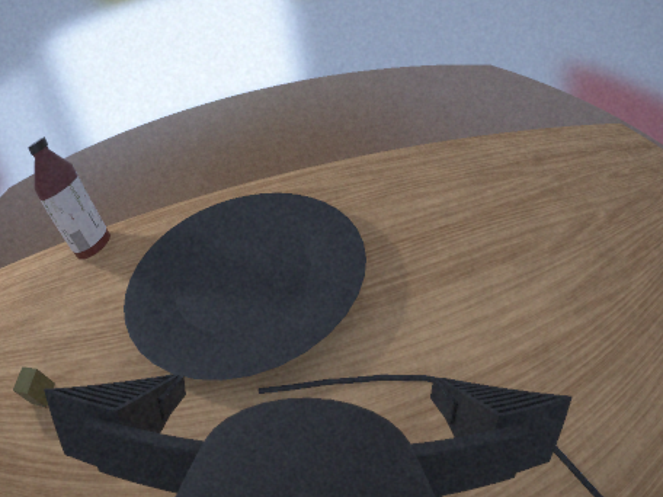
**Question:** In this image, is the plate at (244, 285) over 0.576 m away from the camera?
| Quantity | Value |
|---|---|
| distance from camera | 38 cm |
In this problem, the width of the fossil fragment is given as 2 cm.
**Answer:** No.

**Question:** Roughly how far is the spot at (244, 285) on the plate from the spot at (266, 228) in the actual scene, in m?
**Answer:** 0.112

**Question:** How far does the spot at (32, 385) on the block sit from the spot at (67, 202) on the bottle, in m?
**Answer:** 0.31

